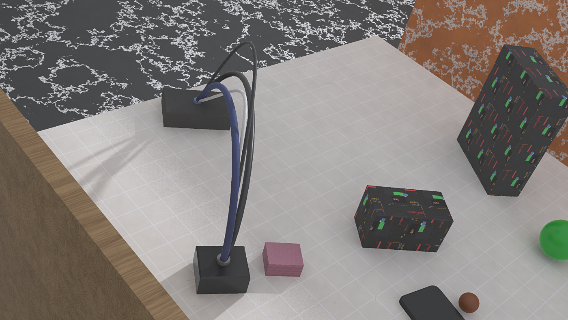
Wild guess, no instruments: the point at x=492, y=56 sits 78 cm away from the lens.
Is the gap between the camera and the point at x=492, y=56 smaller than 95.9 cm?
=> Nope.
